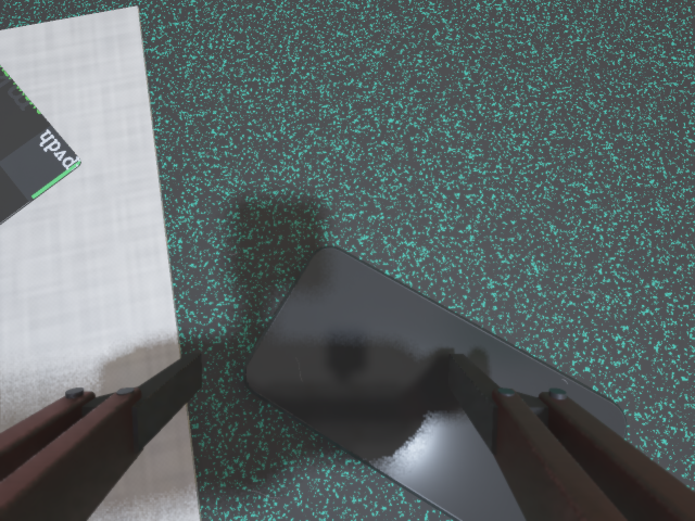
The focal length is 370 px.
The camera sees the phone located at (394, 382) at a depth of 15.9 cm.
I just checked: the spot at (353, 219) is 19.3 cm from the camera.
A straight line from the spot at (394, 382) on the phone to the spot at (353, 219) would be 8.3 cm long.
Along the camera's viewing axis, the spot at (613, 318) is 18.2 cm out.
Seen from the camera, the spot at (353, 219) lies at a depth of 19.3 cm.
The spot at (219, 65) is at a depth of 21.4 cm.
